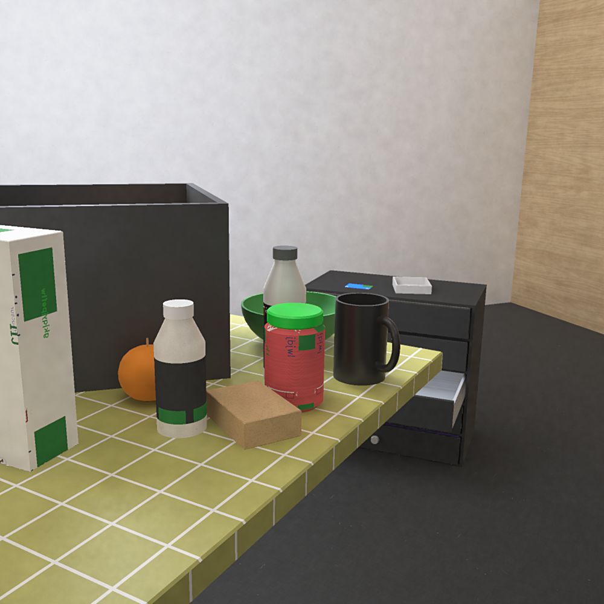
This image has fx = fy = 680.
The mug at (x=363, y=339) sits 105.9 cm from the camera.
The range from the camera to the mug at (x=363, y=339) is 105.9 cm.
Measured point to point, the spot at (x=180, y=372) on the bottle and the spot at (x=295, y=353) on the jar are 16.6 cm apart.
